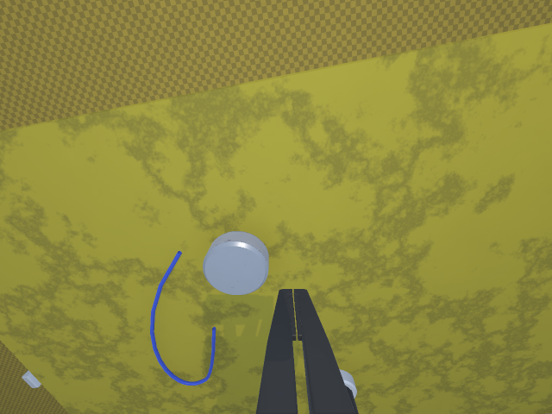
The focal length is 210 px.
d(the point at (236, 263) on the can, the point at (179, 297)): 6 inches
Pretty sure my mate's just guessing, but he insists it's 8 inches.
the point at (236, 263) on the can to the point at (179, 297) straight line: 6 inches
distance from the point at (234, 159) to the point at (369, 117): 6 inches
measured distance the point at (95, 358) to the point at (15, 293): 7 inches
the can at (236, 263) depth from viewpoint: 10 inches
